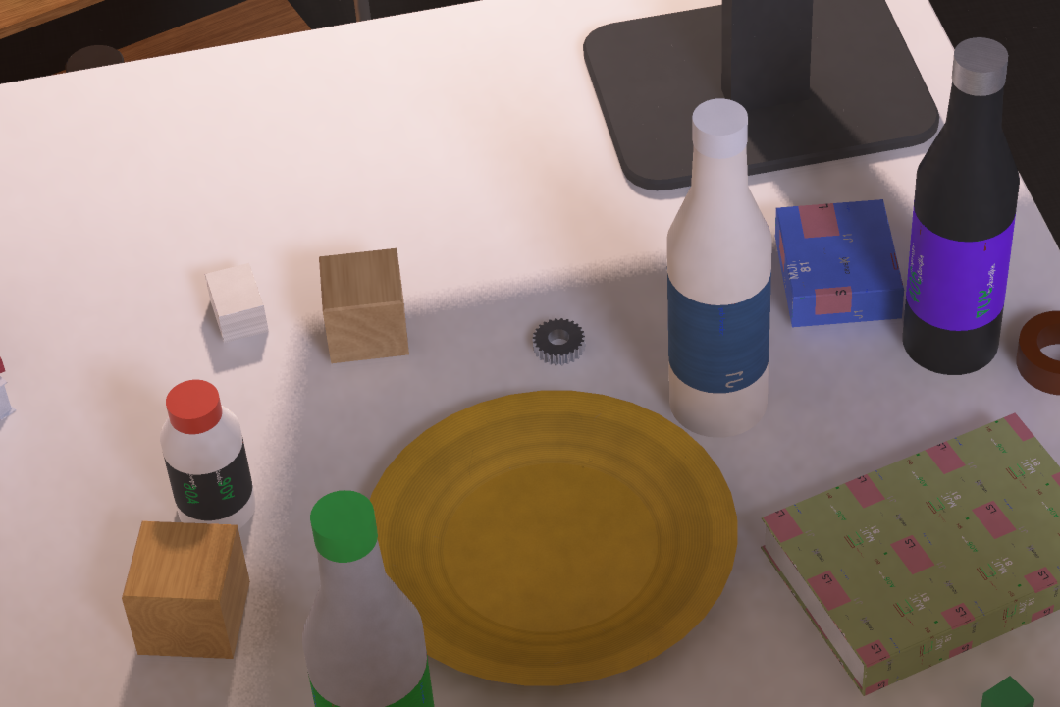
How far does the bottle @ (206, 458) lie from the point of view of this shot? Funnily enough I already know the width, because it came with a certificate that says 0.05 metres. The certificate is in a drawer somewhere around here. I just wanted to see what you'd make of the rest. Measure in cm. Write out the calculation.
Physical span: about 5.0 cm (your figure)
Opposite edges: (166, 465), (245, 447)
Span in pixels = sqrt((245 - 166)^2 + (465 - 447)^2) = 81 px
Focal length: about 2450 px
Distance from the camera = focal length * physical span / span in pixels = 2450 * 5.0 / 81 = 151.2 cm
